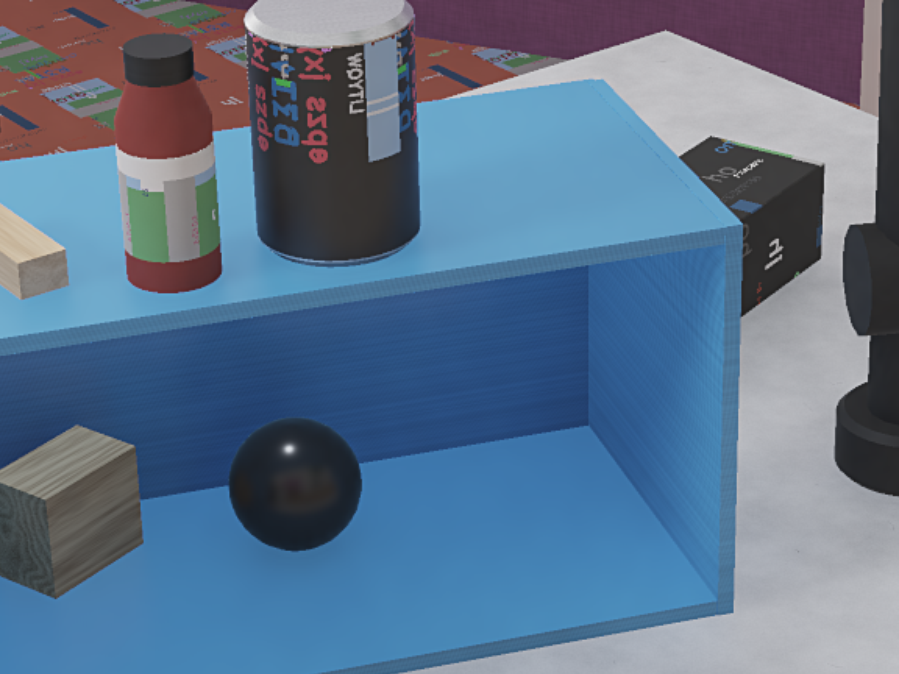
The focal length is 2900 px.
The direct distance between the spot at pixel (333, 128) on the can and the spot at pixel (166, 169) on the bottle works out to 0.07 m.
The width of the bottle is 0.04 m.
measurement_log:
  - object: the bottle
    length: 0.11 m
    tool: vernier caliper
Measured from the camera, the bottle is 1.2 m away.
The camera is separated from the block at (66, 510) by 1.37 m.
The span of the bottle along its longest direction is 0.11 m.
